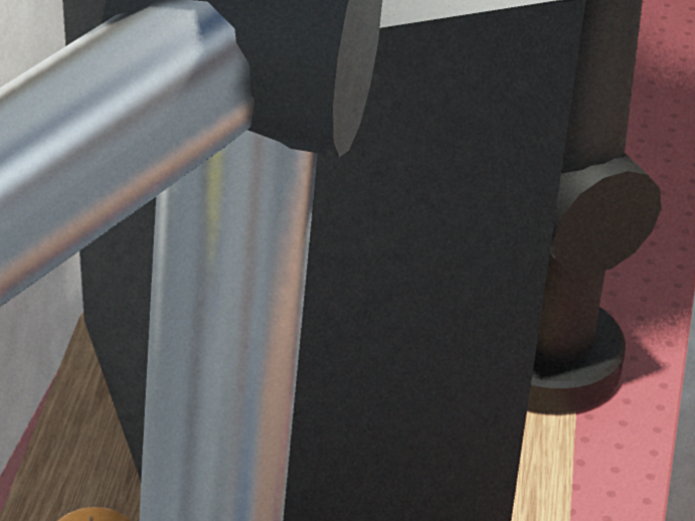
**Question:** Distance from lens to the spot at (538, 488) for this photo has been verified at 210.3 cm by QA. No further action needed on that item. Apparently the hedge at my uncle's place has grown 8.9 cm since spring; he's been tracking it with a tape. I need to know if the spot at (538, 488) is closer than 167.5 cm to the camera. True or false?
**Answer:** false

